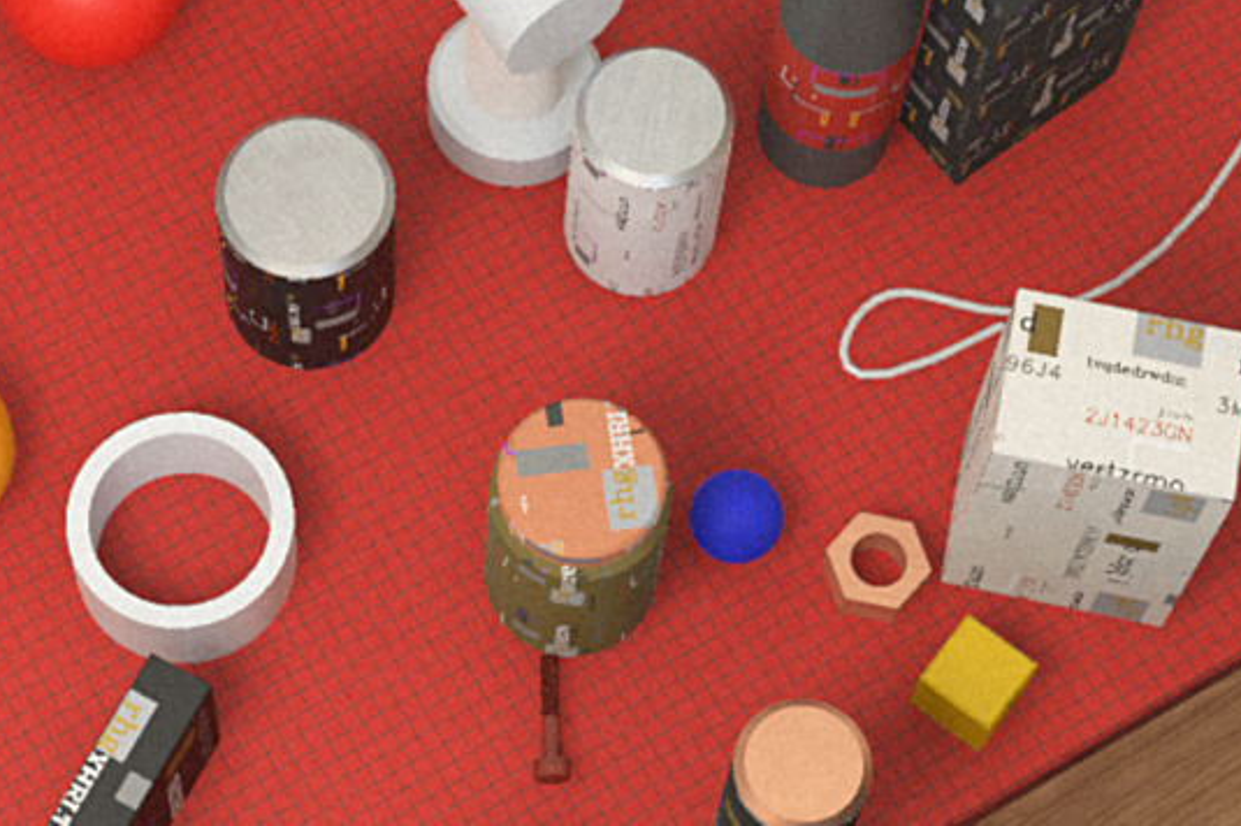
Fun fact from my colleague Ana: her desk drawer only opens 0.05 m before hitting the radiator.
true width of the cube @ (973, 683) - 0.04 m
